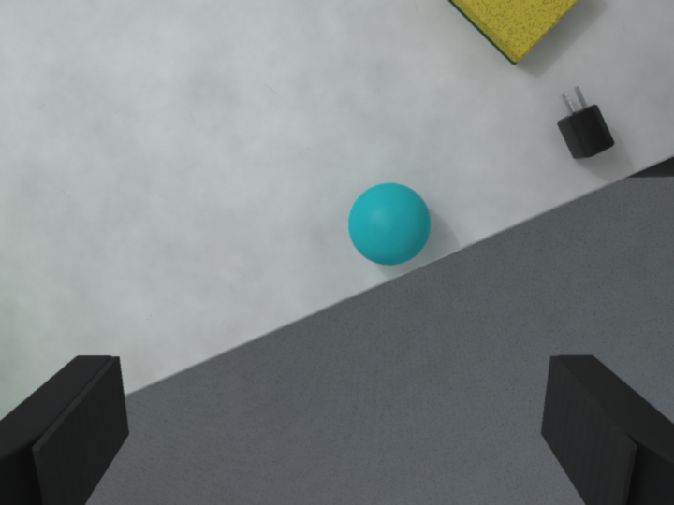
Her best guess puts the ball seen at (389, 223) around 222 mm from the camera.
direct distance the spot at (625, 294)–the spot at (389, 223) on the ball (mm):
858
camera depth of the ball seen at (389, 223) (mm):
385
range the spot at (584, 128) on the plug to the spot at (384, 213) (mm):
166
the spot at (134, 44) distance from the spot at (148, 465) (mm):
1022
